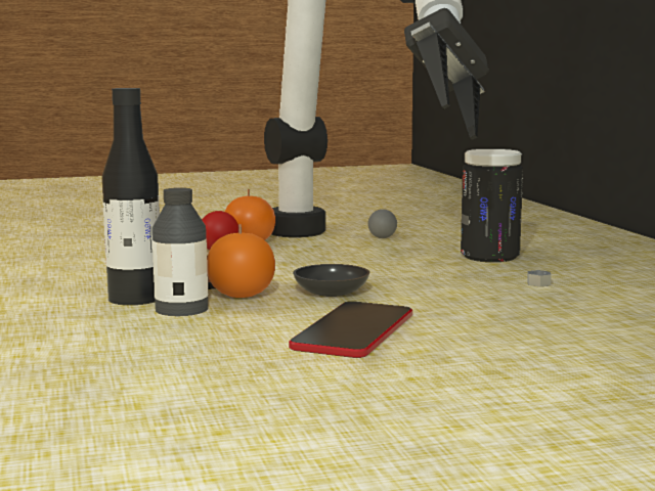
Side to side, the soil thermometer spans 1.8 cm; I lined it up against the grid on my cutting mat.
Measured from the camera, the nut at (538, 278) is 112.1 cm away.
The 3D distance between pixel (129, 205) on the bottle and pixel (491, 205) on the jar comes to 46.5 cm.
